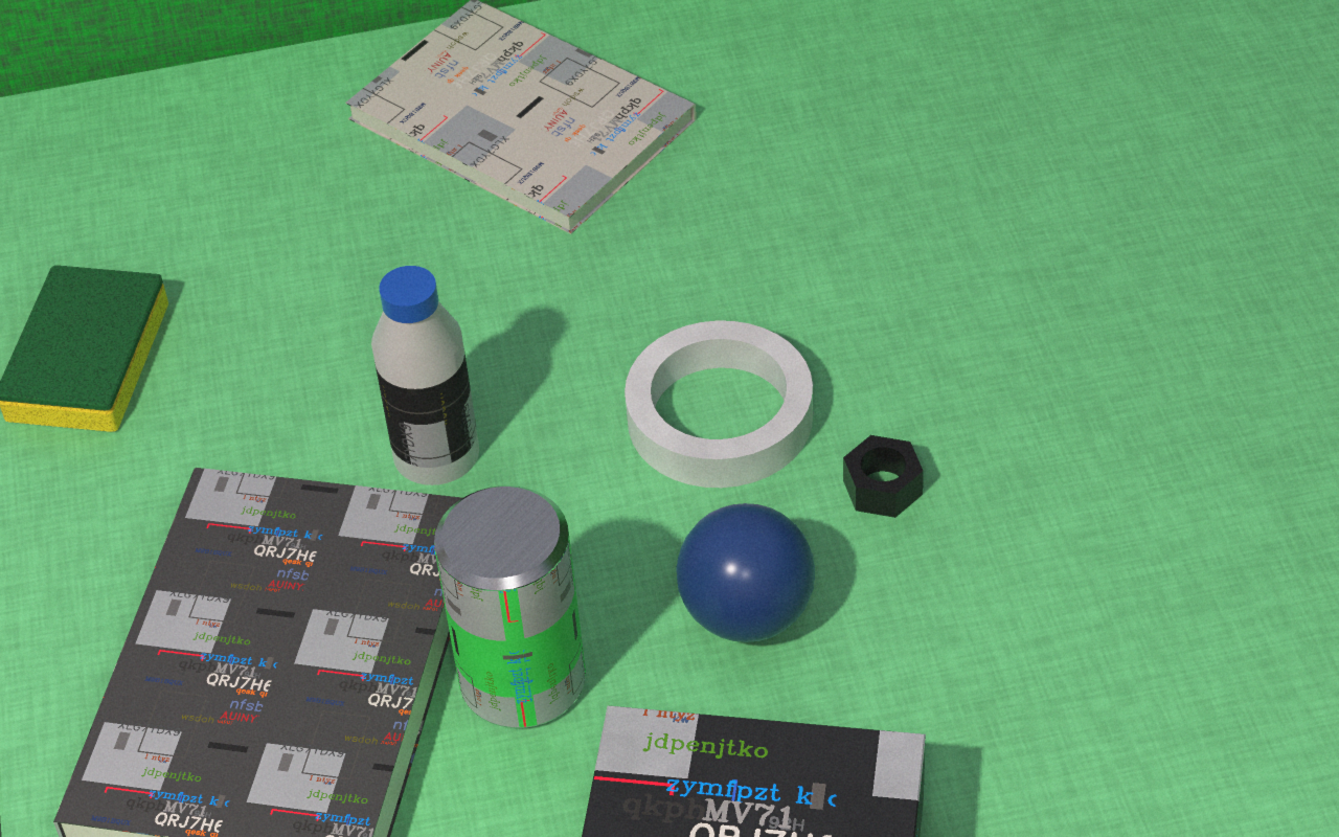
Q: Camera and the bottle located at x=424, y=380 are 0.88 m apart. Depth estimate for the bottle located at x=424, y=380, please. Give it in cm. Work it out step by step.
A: Distance from the camera: about 88.0 cm (your figure)
So the depth is 88.0 cm.
